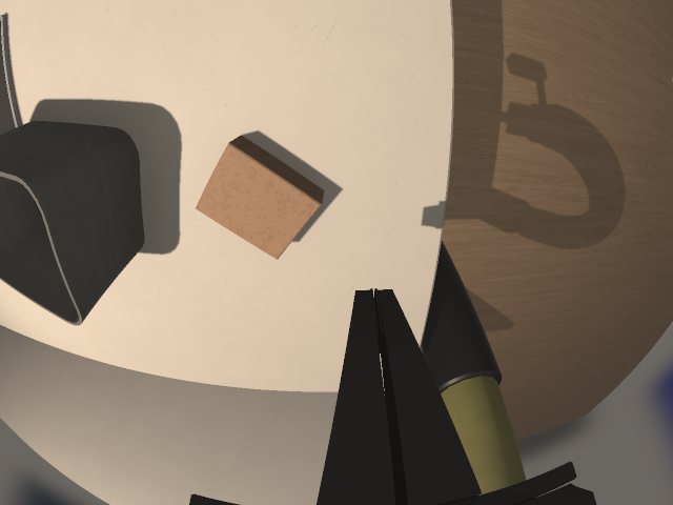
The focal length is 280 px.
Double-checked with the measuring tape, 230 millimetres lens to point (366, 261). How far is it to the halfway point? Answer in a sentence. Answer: That would be 115 millimetres.
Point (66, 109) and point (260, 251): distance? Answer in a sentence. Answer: The distance from point (66, 109) to point (260, 251) is 233 millimetres.
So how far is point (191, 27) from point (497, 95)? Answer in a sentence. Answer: The Euclidean distance from point (191, 27) to point (497, 95) measures 1187 millimetres.
